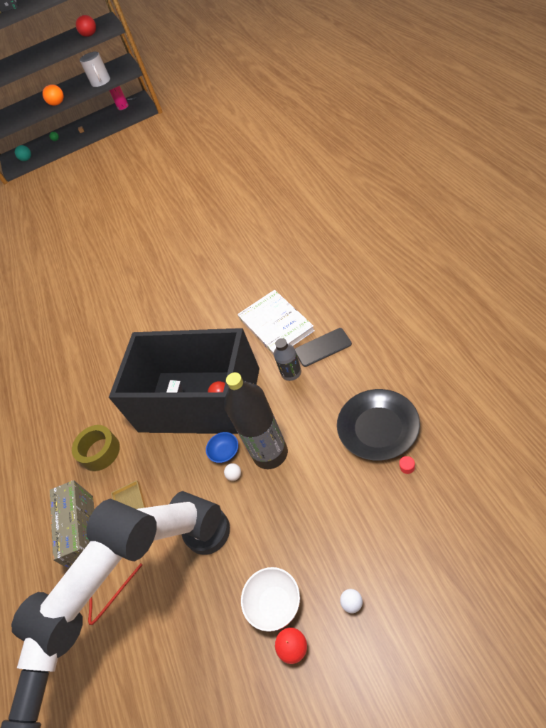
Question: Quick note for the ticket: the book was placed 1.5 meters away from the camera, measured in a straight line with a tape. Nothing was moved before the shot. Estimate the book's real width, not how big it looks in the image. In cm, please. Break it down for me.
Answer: Distance from the camera ≈ 150.0 cm (your figure)
Endpoints: (259, 338), (292, 306)
Apparent size = √((292 - 259)² + (338 - 306)²) = 46 px
Focal length ≈ 550 px
Real size = distance from the camera · apparent size / focal length = 150.0 · 46 / 550 = 12.5 cm
